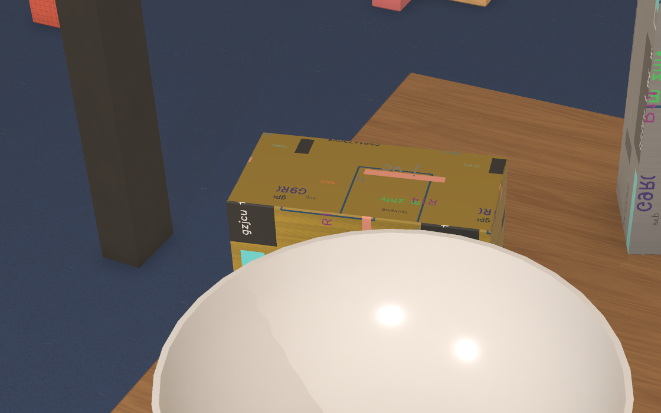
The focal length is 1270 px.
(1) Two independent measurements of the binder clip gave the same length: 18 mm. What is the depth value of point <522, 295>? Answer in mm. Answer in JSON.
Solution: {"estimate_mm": 584}
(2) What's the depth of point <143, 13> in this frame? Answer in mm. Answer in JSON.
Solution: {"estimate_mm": 2728}
